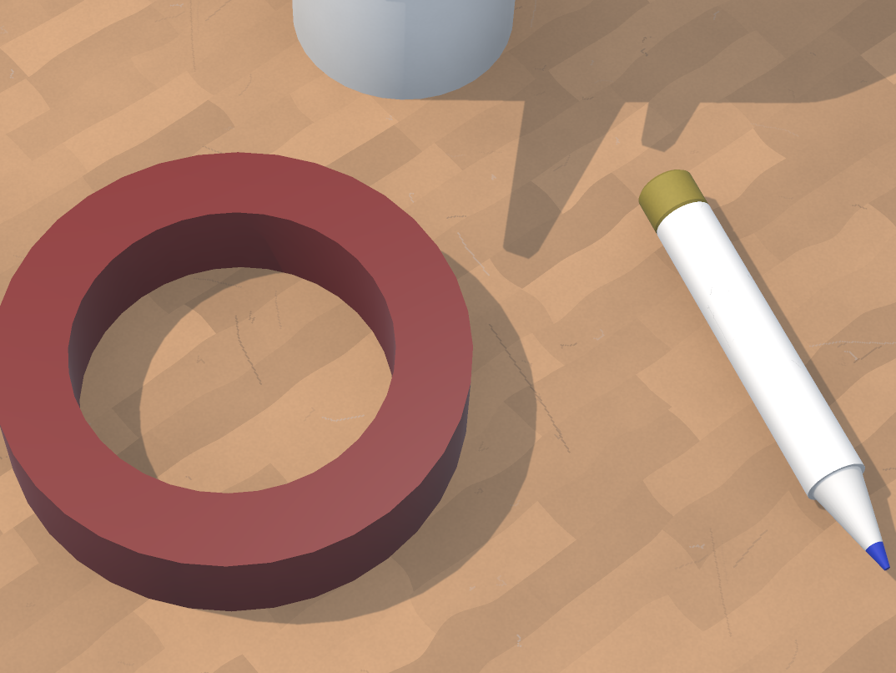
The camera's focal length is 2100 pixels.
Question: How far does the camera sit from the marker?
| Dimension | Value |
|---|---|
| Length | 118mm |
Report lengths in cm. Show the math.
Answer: True span = 11.8 cm (given)
Opposite edges: (656, 176), (887, 568)
Span in pixels = √((887 − 656)² + (568 − 176)²) = 455 px
Depth = focal length × true span / span in pixels = 2100 × 11.8 / 455 = 54.5 cm
